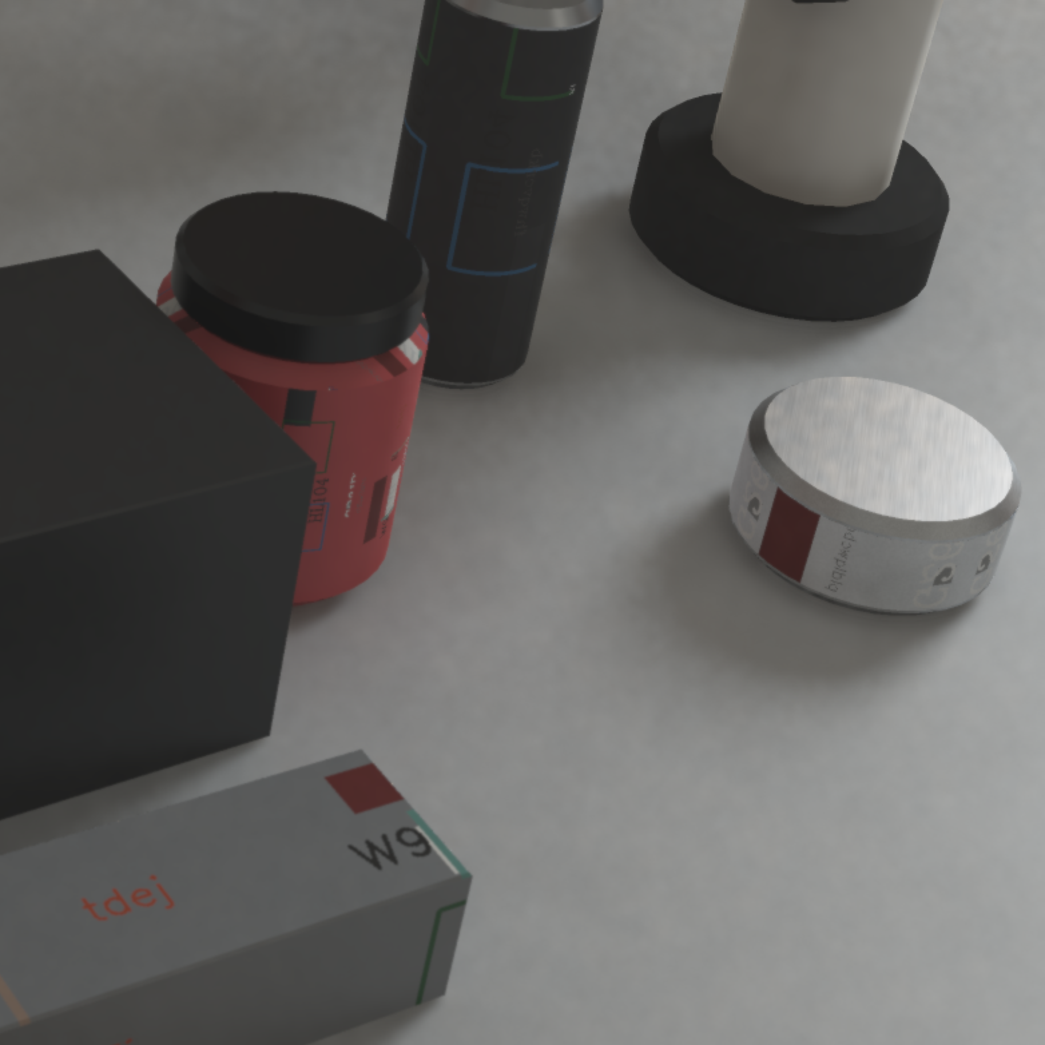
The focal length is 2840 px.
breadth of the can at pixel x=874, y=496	0.08 m
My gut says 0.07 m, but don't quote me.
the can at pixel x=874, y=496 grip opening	0.08 m
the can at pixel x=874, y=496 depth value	0.84 m
